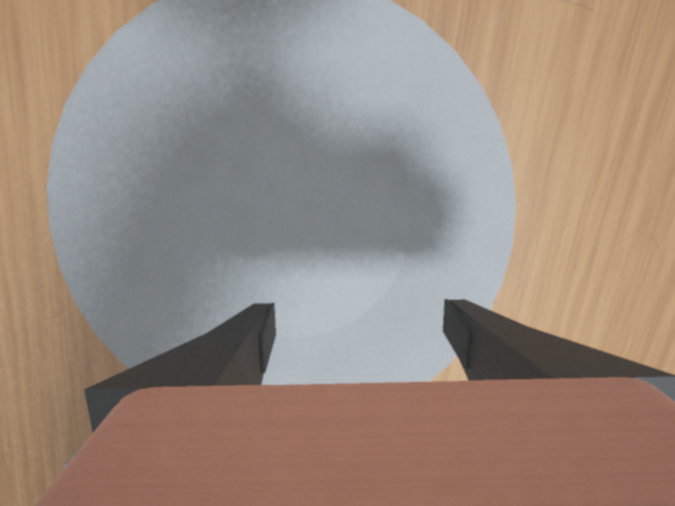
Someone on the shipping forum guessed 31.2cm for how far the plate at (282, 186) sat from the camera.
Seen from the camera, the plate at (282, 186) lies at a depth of 21.3cm.
